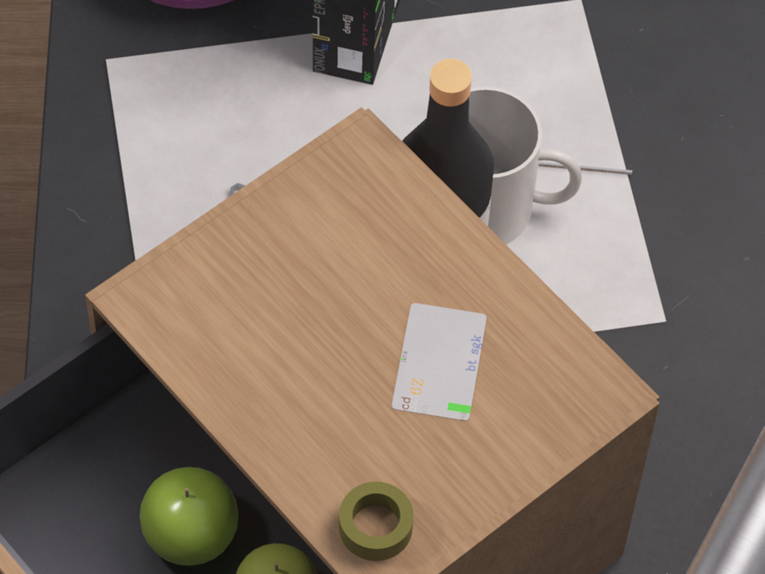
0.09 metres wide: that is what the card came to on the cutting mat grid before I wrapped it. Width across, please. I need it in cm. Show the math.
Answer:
Actual size: about 9.0 cm (your figure)
There's nothing to calculate: the width is 9.0 cm.
